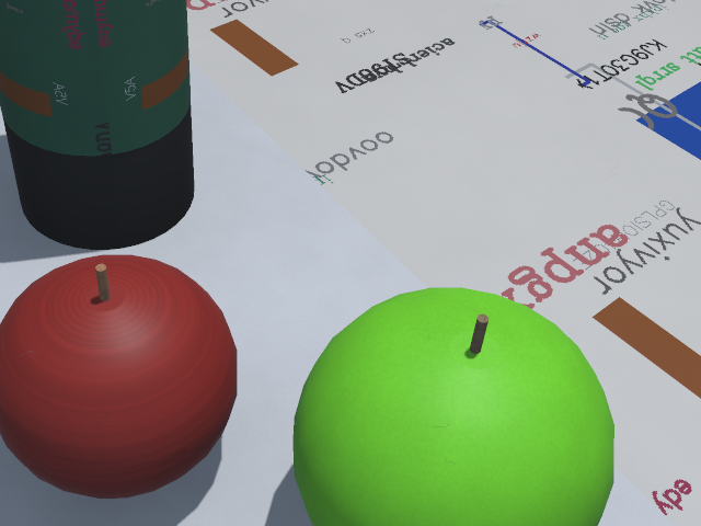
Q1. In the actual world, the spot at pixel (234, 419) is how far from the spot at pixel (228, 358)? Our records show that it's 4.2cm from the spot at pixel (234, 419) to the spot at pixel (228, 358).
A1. 4.2cm

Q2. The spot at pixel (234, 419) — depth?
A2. 28.8cm

